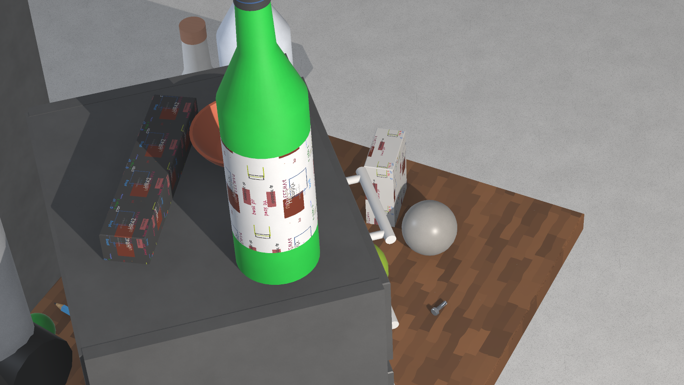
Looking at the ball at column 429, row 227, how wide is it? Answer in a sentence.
It measures about 0.07 meters.
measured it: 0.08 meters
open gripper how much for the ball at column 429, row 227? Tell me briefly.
From what you told me, 0.08 meters.
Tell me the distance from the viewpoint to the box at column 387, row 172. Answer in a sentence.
The depth is 2.45 meters.
